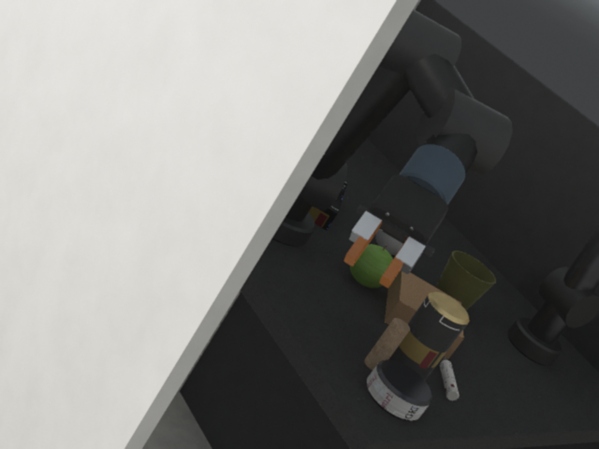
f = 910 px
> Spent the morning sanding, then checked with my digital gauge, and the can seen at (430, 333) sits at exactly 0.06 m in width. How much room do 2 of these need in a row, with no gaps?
0.12 m
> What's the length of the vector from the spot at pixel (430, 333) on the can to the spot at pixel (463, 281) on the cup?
0.29 m
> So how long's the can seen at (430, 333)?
0.1 m
